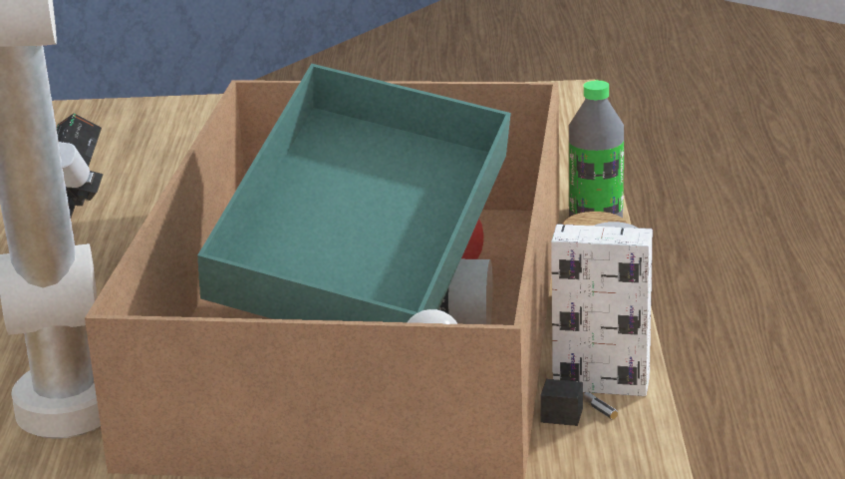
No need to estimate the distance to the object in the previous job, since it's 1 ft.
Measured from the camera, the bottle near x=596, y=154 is 6.7 ft away.
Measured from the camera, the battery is 5.6 ft away.
